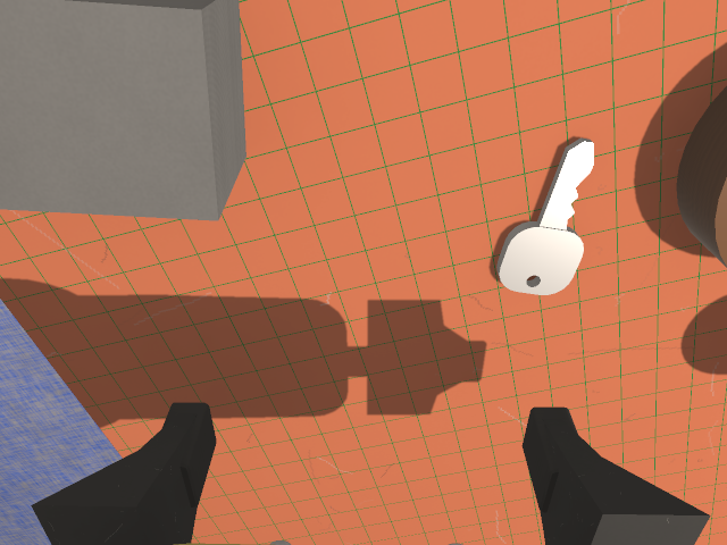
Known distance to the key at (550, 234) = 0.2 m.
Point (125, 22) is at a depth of 0.12 m.
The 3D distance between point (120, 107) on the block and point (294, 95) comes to 0.06 m.
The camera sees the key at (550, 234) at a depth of 0.2 m.
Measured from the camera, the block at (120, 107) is 0.13 m away.
